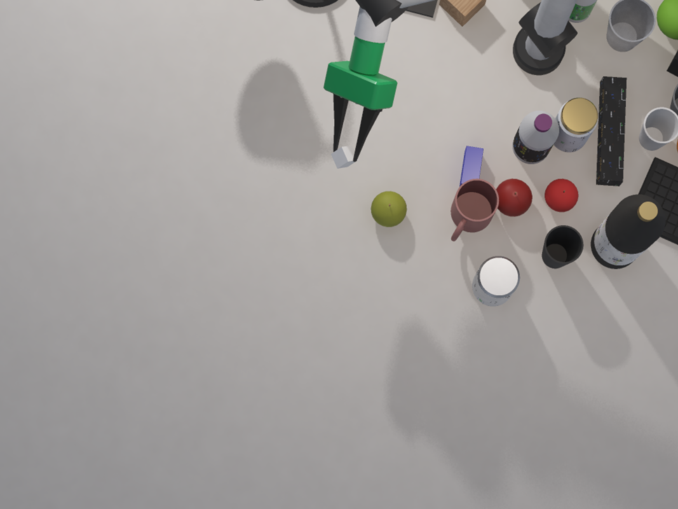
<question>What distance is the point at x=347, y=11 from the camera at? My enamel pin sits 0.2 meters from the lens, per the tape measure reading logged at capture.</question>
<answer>3.07 meters.</answer>
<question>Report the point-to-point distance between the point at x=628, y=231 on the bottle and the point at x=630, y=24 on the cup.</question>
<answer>0.51 meters.</answer>
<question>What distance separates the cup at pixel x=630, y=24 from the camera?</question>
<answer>3.07 meters.</answer>
